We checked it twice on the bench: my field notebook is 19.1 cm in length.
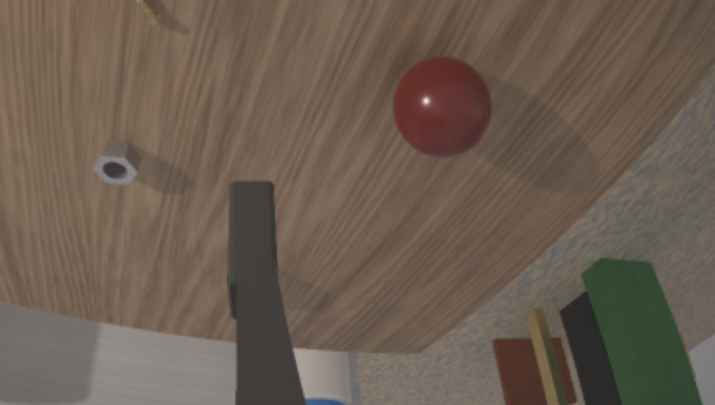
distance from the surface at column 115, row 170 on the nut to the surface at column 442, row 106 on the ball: 15.3 cm
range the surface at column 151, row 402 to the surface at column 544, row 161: 45.7 cm
